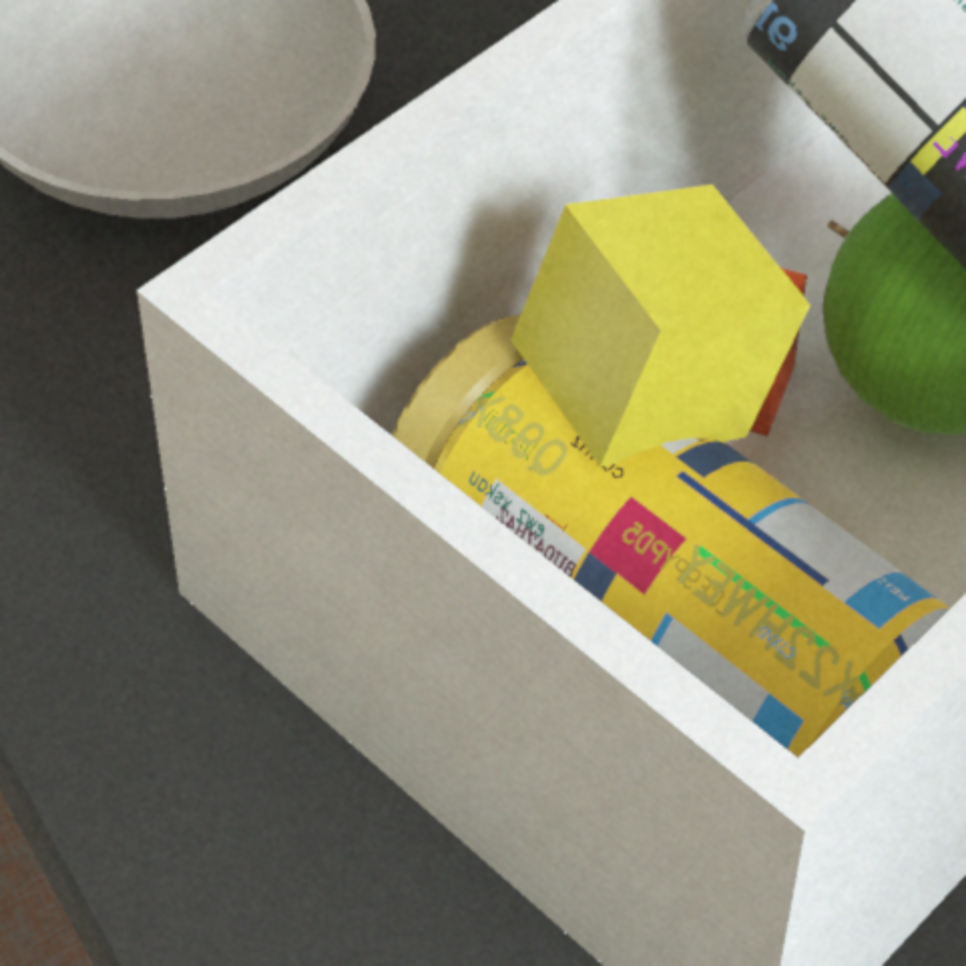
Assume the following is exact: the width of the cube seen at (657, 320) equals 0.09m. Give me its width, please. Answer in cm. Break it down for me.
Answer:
Real size = 9.0 cm (as stated)
So the width is 9.0 cm.
